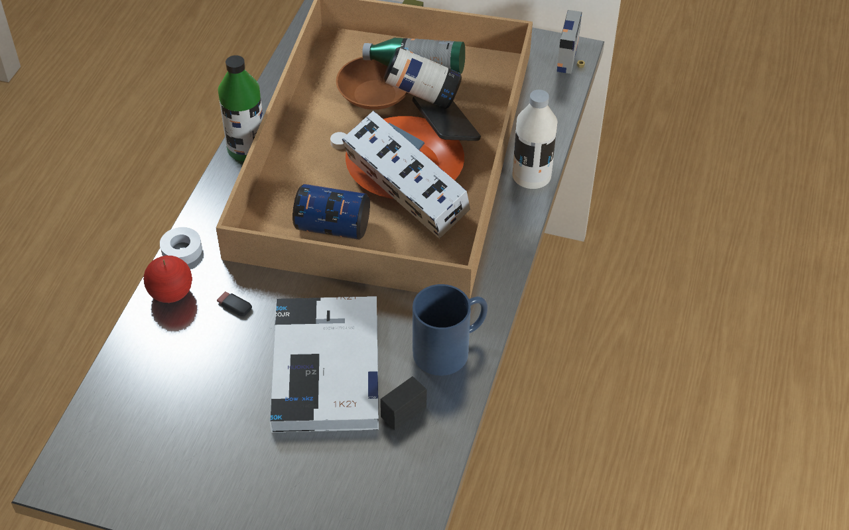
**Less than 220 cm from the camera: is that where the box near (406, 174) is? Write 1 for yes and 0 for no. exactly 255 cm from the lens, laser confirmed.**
0

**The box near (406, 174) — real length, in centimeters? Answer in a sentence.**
It's 28 cm long.

